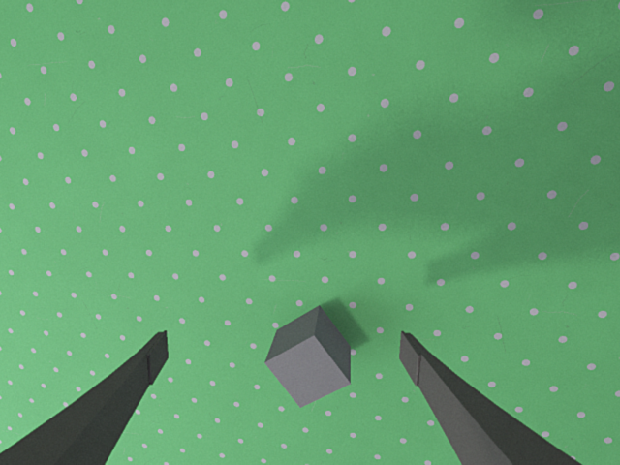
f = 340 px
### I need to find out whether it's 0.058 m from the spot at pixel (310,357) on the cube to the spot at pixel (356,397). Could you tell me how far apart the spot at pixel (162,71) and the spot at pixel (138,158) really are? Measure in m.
0.052 m or so.

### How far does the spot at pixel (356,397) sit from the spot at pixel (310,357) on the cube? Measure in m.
It comes to 0.067 m.

